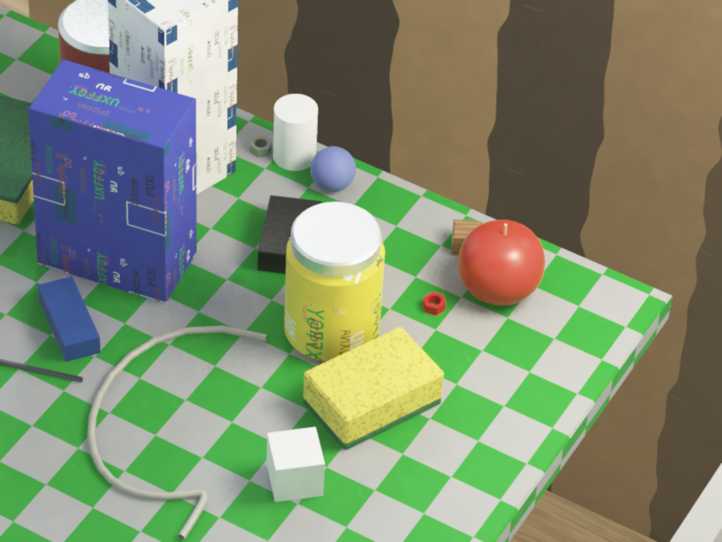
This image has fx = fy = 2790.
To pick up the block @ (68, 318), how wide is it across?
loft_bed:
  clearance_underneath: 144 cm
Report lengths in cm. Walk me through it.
Distance from the camera ≈ 214.4 cm
Endpoints: (50, 326), (87, 310)
Apparent size = √((87 − 50)² + (326 − 310)²) = 40 px
Real size = distance from the camera × apparent size ÷ focal length = 214.4 × 40 ÷ 2790 = 3.1 cm
